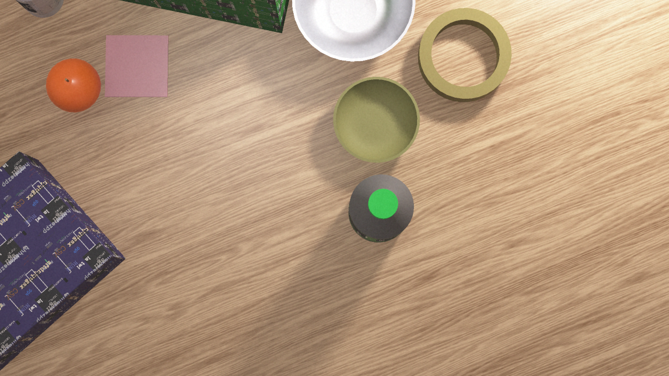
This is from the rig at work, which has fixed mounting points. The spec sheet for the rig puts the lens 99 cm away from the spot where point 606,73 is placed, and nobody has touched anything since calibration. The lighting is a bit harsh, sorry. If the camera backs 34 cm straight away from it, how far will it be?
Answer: 133 cm
